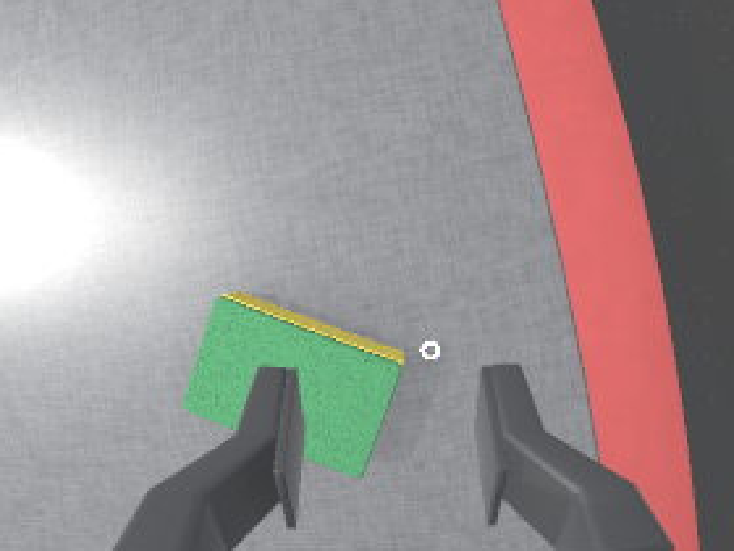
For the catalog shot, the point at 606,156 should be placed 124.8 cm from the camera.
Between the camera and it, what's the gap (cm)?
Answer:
119.3
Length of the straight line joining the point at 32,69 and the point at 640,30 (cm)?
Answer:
94
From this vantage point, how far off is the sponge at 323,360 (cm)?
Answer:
33.4
